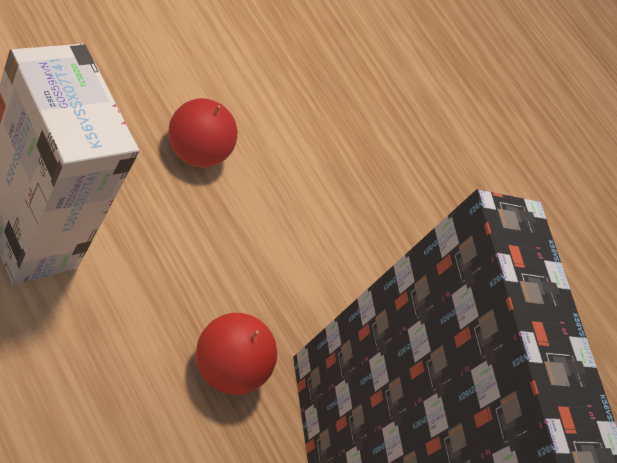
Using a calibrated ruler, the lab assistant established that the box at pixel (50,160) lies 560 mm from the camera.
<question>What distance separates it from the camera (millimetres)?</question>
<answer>The camera is 560 mm from the box at pixel (50,160).</answer>
